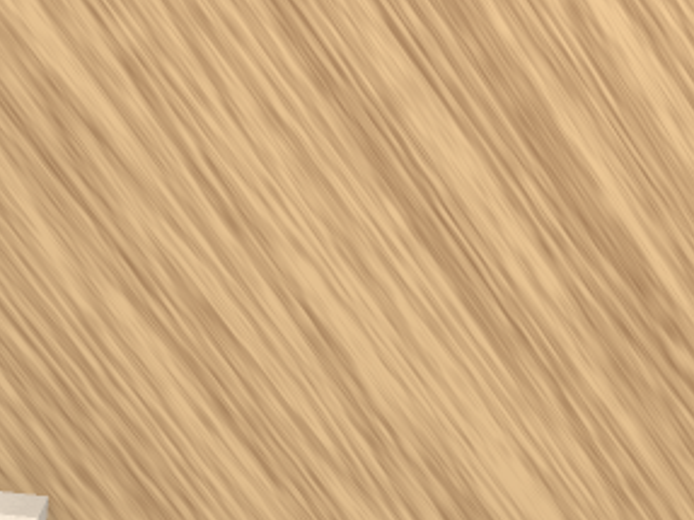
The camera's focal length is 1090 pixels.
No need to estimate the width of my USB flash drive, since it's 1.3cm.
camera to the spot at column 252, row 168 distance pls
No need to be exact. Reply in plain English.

Roughly 30cm from the viewpoint.

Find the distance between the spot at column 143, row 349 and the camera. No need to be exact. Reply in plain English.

I'd say 31cm.

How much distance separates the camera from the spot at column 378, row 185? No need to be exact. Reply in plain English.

Around 31cm.

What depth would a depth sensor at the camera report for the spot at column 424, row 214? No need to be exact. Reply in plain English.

31cm or so.

